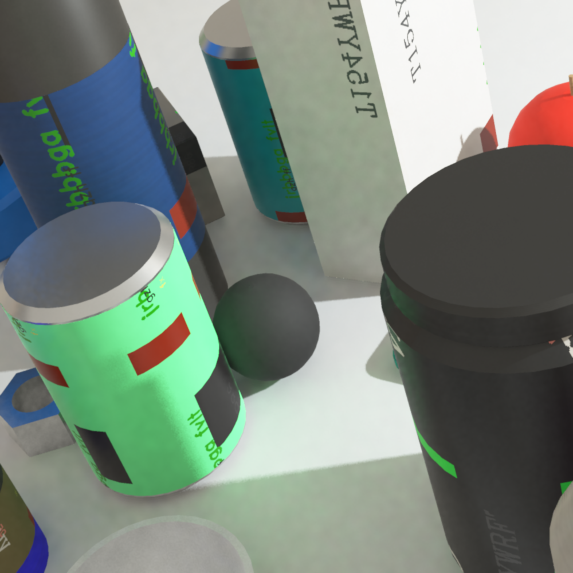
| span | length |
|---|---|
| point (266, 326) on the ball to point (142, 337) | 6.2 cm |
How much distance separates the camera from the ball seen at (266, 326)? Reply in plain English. The distance between the lens and the ball seen at (266, 326) is 41.2 cm.
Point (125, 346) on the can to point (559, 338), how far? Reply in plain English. The vector from point (125, 346) on the can to point (559, 338) has a length of 15.1 cm.
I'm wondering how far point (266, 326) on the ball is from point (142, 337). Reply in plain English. The 3D distance between point (266, 326) on the ball and point (142, 337) comes to 6.2 cm.
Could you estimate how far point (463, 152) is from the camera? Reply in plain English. Relative to the camera, point (463, 152) sits at a depth of 46.7 cm.
